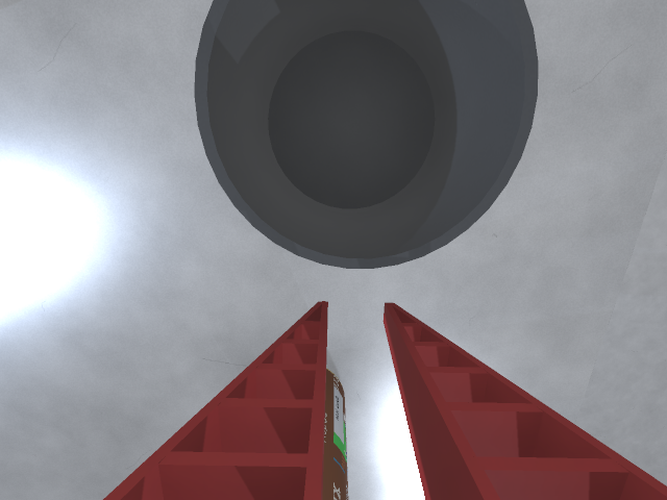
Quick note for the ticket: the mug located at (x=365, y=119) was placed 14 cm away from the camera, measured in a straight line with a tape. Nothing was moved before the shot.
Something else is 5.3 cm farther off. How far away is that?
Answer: 19.3 cm
